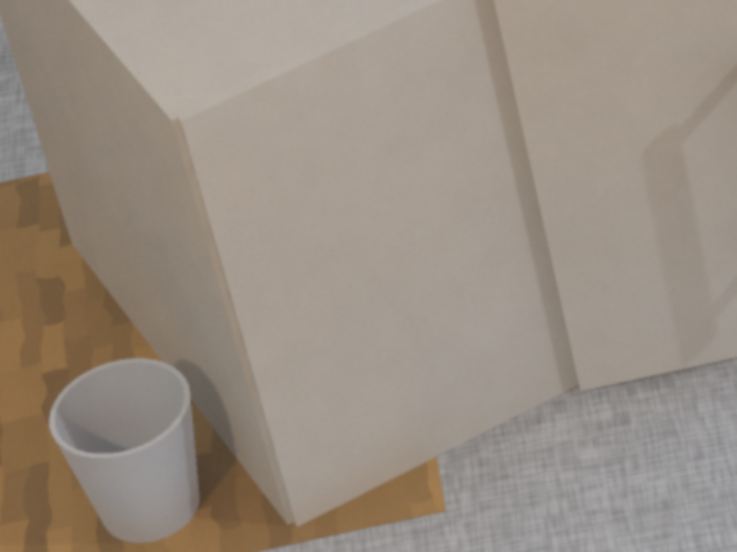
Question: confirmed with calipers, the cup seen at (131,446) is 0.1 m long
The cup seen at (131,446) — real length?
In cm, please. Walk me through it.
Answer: Real size ≈ 10.0 cm (from the question)
So the length is 10.0 cm.
